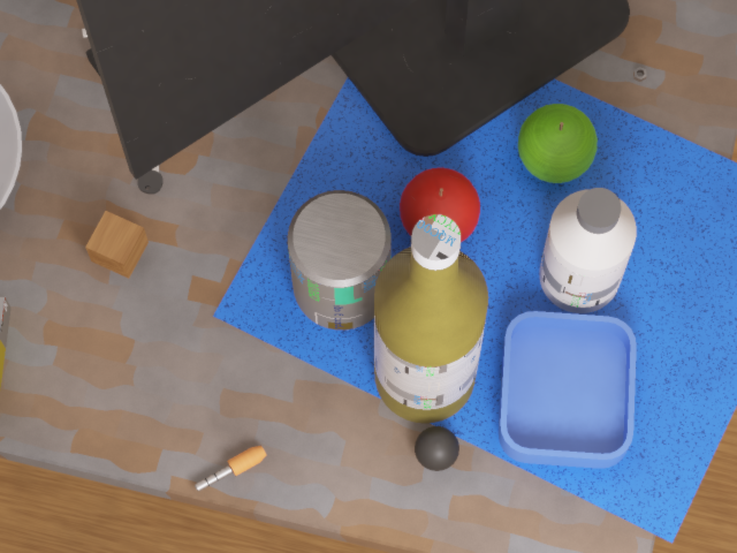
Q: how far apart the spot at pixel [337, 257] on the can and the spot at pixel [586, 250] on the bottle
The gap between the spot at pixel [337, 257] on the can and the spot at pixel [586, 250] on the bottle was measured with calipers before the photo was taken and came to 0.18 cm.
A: I think there's been a mix-up: it looks like 0.18 m, not 0.18 cm.
